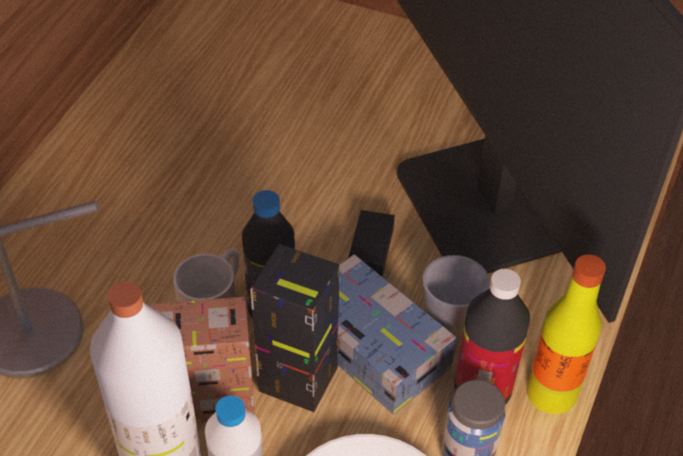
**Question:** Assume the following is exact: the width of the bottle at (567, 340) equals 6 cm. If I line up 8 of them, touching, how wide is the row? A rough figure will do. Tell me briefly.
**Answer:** It works out to 48 cm.

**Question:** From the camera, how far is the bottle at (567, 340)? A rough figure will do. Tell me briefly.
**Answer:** It's 120 cm away.

